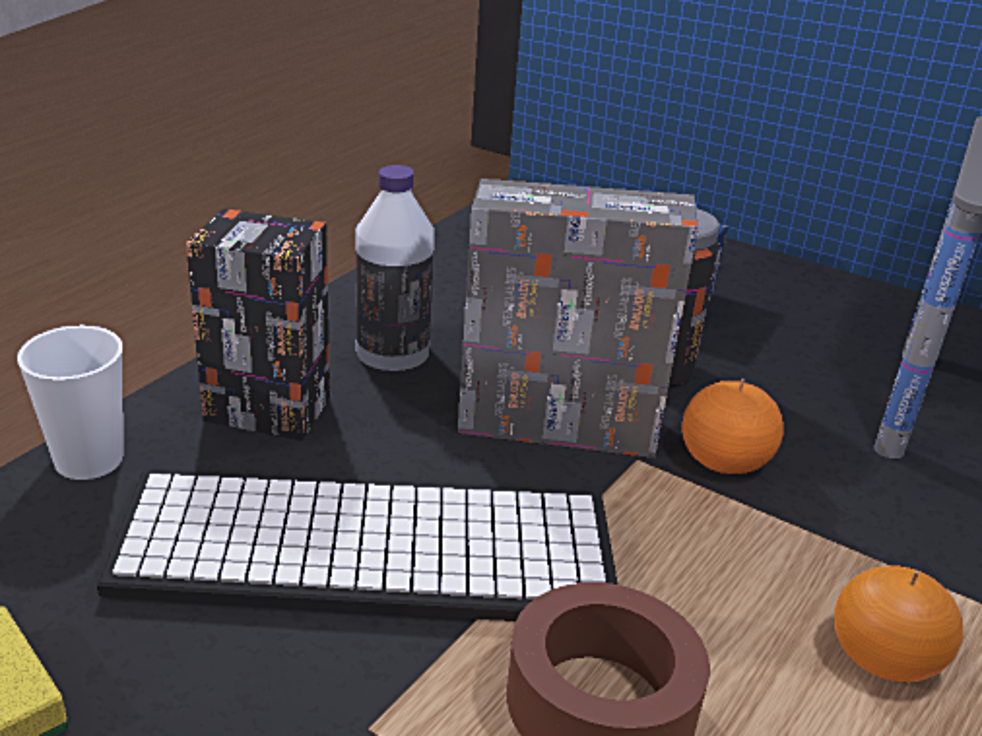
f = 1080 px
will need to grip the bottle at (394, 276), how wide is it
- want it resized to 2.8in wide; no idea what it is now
About 2.6in
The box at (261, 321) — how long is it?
About 7.2in
